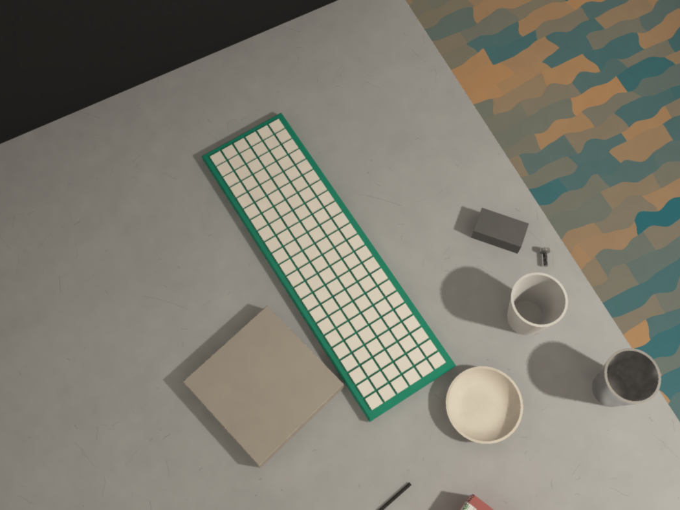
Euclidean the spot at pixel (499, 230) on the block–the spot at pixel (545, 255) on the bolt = 7 cm
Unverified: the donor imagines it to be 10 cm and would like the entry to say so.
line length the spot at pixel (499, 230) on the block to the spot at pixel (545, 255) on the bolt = 7 cm
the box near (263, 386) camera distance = 96 cm
